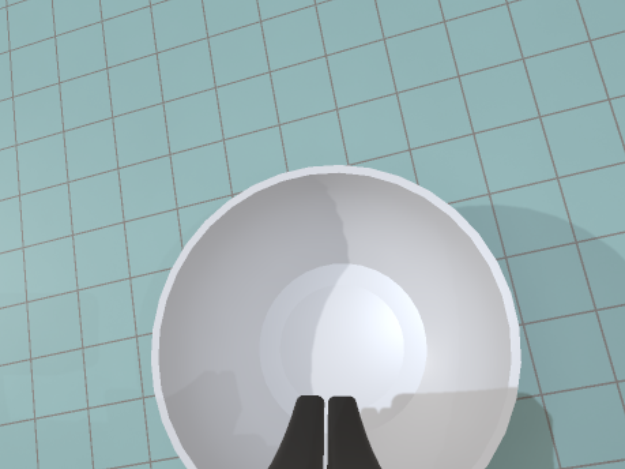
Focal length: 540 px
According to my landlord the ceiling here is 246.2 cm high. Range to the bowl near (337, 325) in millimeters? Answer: Around 221 mm
